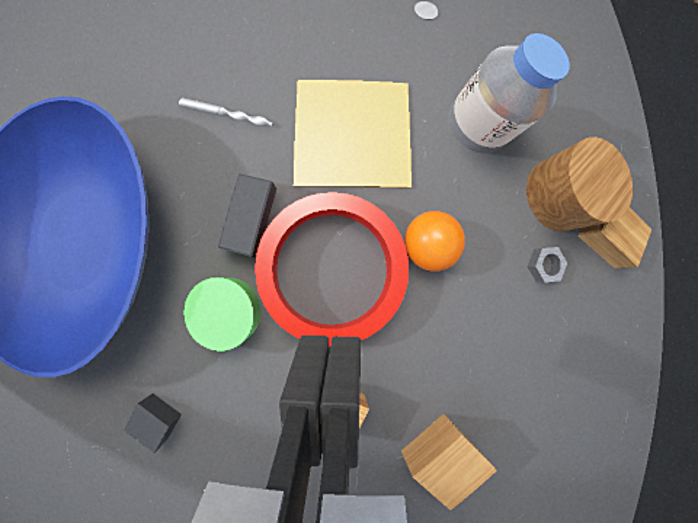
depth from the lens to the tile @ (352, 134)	26.9 cm.
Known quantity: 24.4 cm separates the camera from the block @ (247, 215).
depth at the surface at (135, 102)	26.7 cm.
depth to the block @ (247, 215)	24.4 cm.
